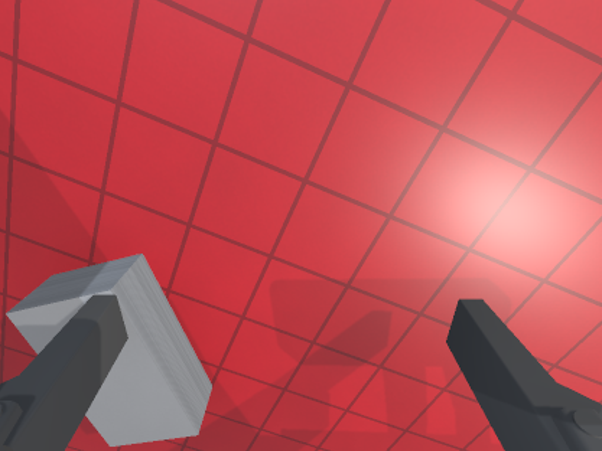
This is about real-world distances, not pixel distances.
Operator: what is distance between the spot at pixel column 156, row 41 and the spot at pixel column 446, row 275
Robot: ~104mm
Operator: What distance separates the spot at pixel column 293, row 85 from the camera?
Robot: ~88mm
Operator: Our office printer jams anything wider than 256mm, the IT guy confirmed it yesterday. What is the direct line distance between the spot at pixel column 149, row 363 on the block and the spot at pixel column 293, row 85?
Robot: ~89mm
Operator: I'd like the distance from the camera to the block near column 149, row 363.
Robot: ~101mm
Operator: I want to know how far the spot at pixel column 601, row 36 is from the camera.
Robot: ~83mm
